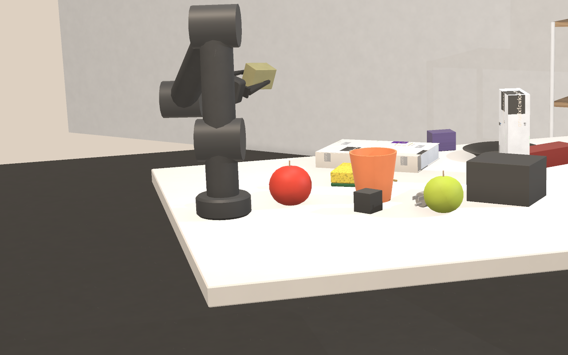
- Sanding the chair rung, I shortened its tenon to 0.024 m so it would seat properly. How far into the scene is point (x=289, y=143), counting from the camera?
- 6.39 m
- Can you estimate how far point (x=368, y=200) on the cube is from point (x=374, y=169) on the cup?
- 0.08 m
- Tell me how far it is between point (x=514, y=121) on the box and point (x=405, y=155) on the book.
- 0.26 m
